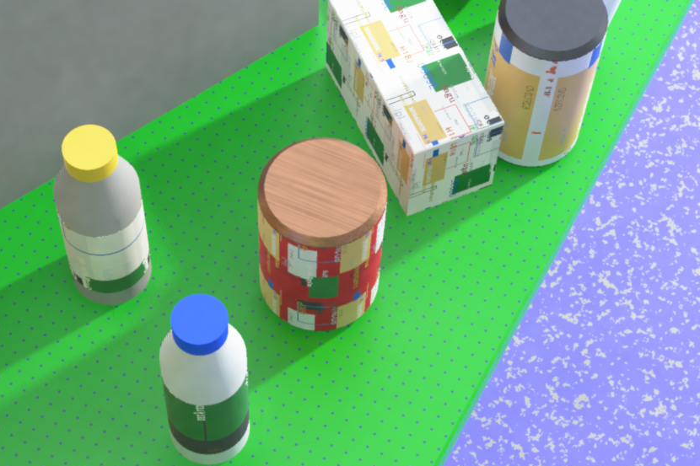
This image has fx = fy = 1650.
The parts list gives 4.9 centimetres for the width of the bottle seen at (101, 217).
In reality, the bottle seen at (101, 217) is 4.9 centimetres wide.
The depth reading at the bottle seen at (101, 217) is 94.5 centimetres.
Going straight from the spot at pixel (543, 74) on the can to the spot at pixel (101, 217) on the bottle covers 27.9 centimetres.
